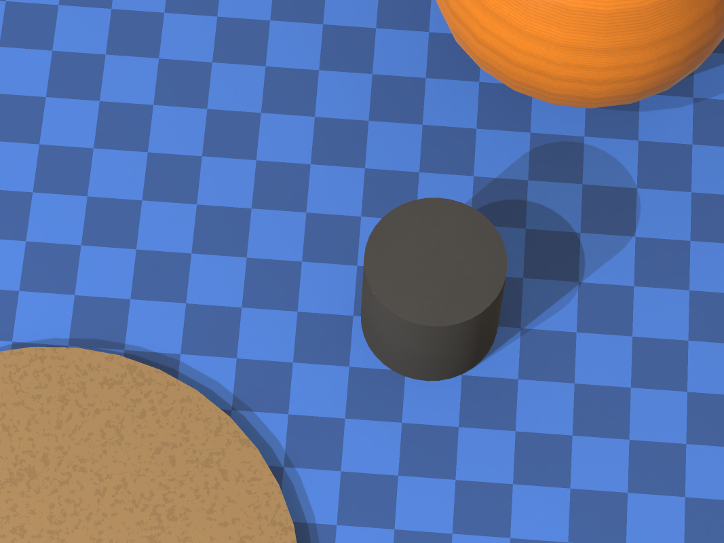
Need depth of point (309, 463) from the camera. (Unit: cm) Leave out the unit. 54.3
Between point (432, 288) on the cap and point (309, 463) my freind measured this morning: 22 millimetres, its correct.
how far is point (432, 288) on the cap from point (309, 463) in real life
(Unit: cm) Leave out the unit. 2.2
